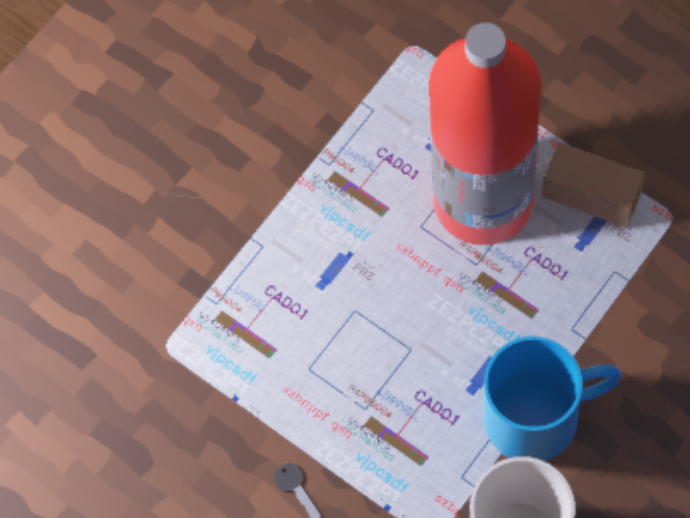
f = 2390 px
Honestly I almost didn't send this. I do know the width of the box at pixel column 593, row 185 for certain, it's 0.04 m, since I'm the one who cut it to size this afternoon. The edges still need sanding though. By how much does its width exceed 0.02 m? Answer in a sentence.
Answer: Going by the figure you gave, it's 0.02 m.
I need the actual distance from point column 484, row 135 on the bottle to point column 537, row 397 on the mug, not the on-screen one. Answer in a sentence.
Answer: The Euclidean distance from point column 484, row 135 on the bottle to point column 537, row 397 on the mug measures 0.22 m.
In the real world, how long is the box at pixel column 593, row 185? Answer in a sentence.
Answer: The longest visible dimension of the box at pixel column 593, row 185 is 0.07 m.
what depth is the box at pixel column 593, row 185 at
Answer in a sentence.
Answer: The range from the camera to the box at pixel column 593, row 185 is 1.68 m.
